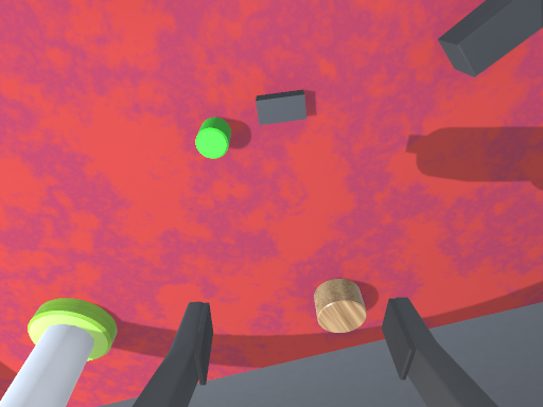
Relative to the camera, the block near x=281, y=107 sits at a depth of 9.8 inches.
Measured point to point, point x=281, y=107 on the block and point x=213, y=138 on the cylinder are 2.2 inches apart.
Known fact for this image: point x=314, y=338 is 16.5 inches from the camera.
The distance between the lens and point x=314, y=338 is 16.5 inches.
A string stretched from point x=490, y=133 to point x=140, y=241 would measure 12.9 inches.
